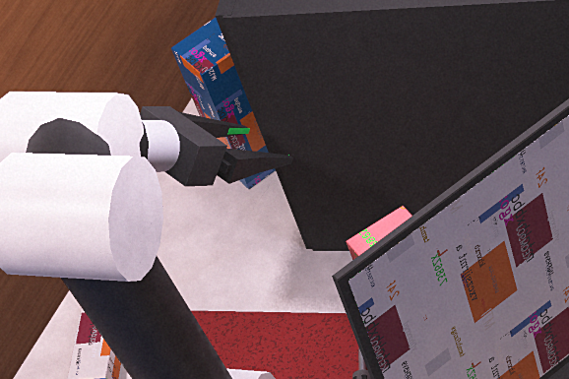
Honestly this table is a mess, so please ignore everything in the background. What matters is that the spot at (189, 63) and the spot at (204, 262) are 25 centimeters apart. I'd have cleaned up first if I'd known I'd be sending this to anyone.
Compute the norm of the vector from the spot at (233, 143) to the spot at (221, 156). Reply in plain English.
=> 36 centimeters
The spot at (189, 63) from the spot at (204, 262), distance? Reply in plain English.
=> You said it's 25 centimeters.
